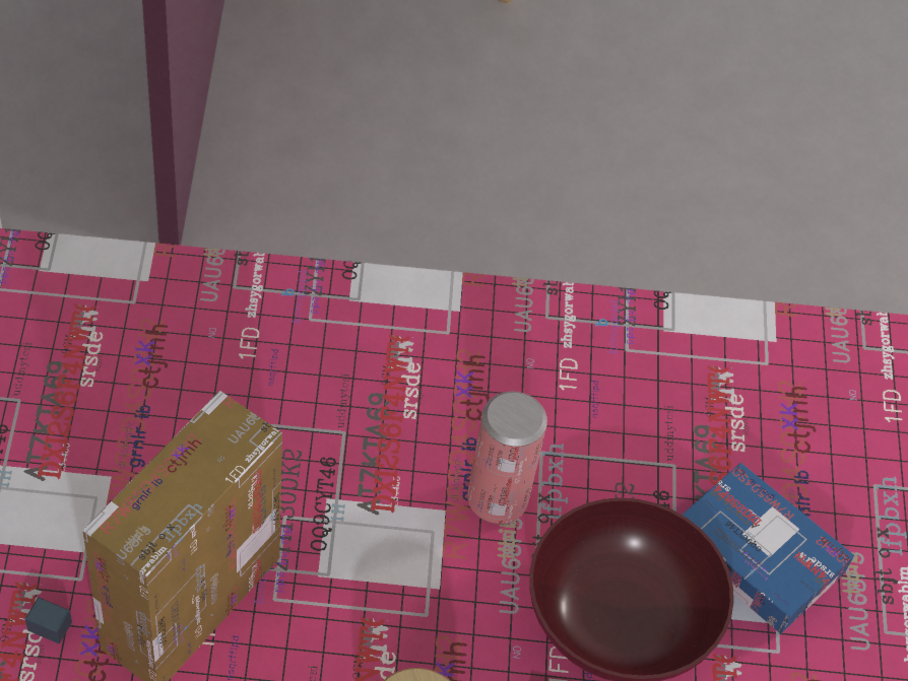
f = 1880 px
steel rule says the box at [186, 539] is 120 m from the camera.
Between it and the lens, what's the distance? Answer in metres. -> That 120 m doesn't fit this picture. I'd estimate 1.38 m.
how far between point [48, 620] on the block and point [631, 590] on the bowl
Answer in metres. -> 0.49 m
